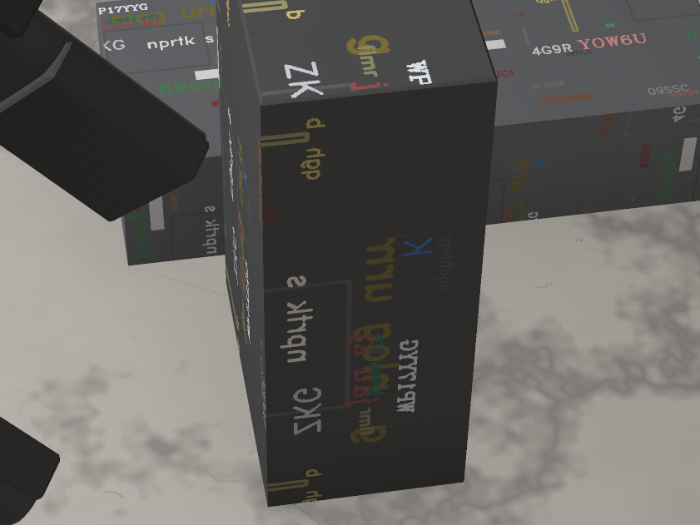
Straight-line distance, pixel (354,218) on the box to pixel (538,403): 14.1 centimetres.
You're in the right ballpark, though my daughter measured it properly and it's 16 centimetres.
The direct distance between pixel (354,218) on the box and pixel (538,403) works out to 16 centimetres.
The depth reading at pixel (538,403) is 80.4 centimetres.
